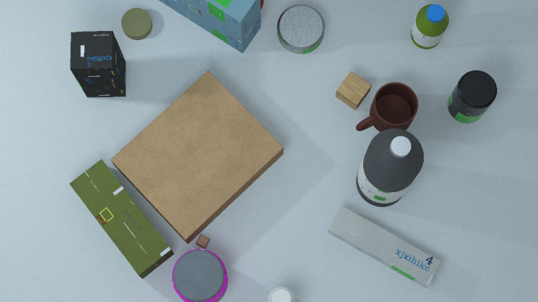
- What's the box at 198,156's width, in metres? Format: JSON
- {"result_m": 0.23}
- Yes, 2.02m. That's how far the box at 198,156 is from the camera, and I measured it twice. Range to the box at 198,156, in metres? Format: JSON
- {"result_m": 2.02}
